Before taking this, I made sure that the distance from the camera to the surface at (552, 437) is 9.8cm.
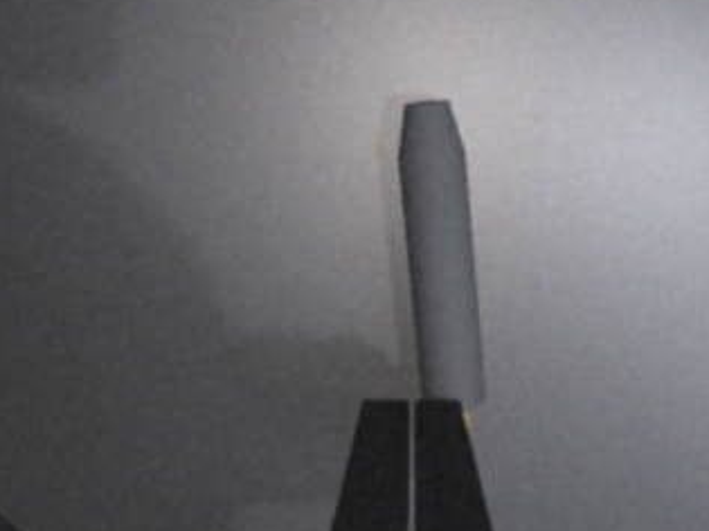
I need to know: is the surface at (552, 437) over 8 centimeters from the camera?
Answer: Yes
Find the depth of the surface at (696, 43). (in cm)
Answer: Roughly 8 centimeters
